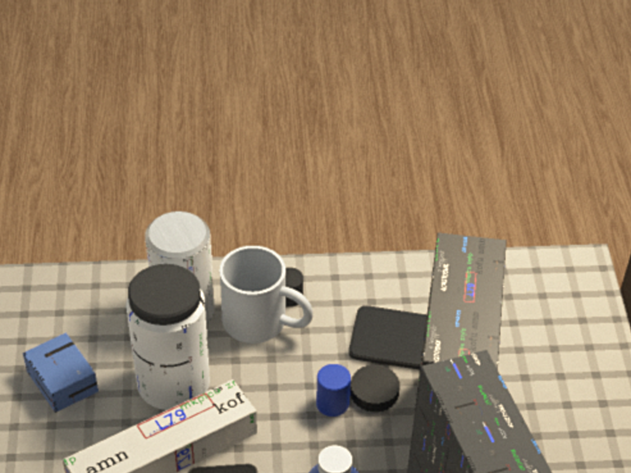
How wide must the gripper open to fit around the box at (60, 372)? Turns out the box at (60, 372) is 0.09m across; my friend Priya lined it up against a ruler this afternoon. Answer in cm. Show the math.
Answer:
Physical size: about 9.0 cm (as stated)
No estimate is needed, so the answer is 9.0 cm.
